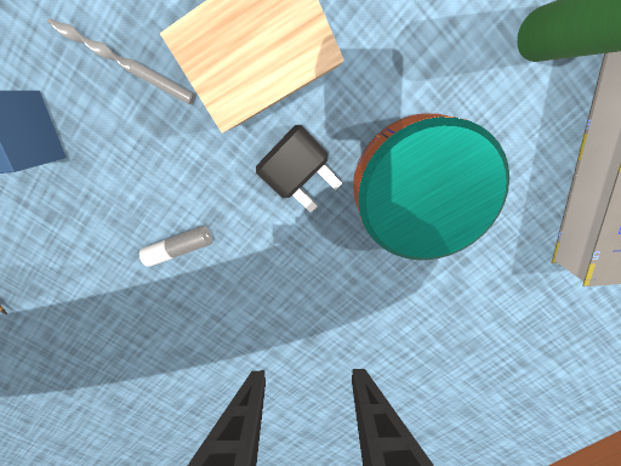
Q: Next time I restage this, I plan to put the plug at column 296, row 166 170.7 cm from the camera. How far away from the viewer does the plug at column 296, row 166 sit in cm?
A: about 18.8 cm
